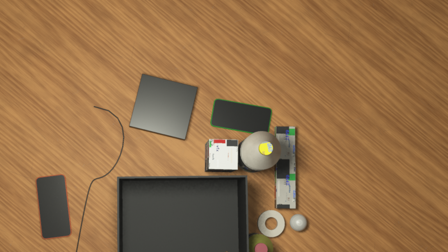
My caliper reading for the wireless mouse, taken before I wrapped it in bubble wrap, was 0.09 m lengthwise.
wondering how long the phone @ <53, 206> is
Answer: Roughly 0.16 m.
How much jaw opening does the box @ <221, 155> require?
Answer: Probably around 0.08 m.
